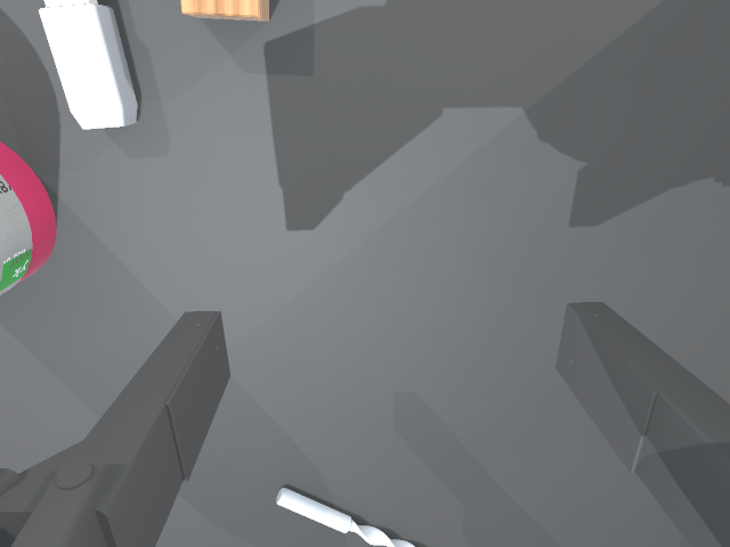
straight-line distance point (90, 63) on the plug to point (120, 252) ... 7.3 cm.
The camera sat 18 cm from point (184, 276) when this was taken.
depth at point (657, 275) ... 18.2 cm.
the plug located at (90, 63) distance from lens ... 13.6 cm.
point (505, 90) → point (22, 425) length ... 25.6 cm.
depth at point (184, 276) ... 18 cm.
